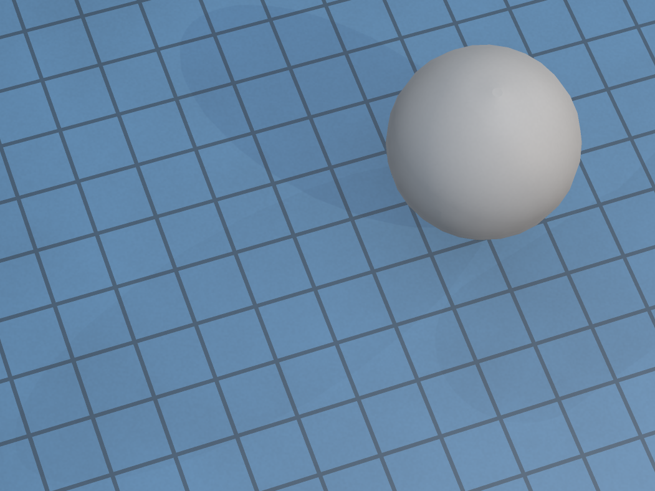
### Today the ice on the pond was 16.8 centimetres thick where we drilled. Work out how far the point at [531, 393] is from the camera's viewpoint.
51.3 centimetres

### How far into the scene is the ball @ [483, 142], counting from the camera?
49.4 centimetres

